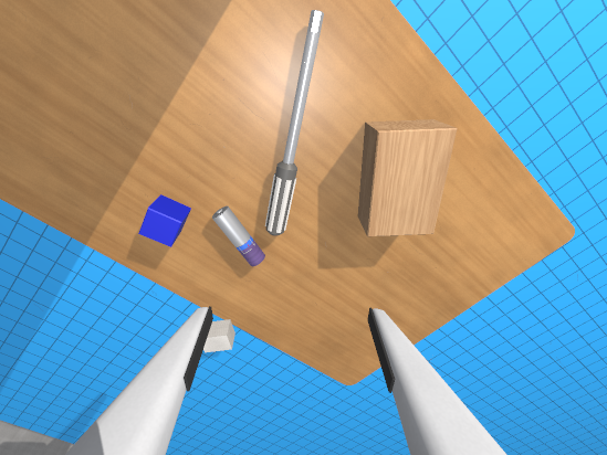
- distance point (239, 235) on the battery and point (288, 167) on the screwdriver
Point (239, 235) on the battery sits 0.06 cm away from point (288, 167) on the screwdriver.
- About 0.06 m, going by the photo. Is 0.06 cm a typo?
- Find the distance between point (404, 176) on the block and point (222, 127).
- 0.12 m
